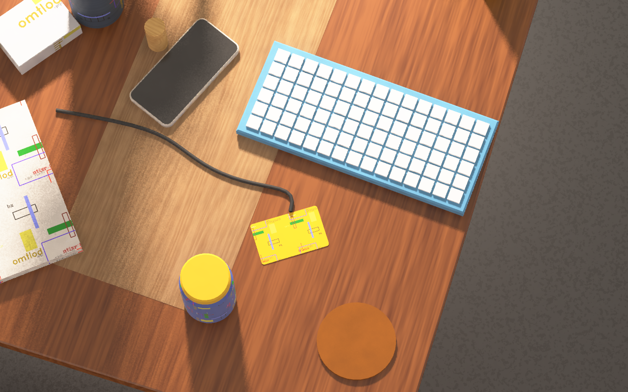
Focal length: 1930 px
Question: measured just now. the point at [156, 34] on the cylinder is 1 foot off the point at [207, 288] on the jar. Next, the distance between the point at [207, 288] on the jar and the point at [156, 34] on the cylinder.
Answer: 1 foot.

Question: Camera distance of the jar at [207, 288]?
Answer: Approximately 6 feet.

